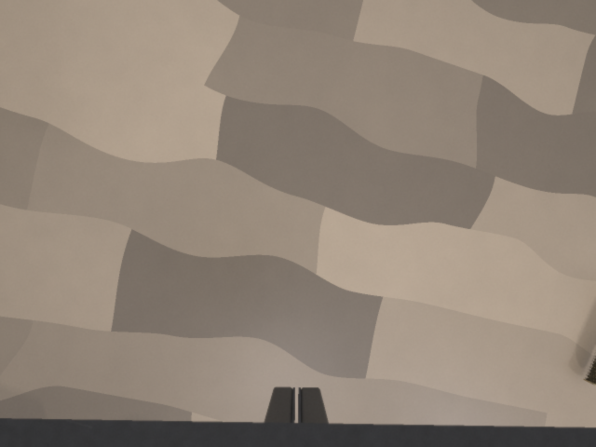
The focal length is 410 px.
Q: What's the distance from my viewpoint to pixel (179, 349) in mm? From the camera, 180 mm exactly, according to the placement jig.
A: 180 mm
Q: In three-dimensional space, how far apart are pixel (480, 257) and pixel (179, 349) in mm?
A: About 150 mm
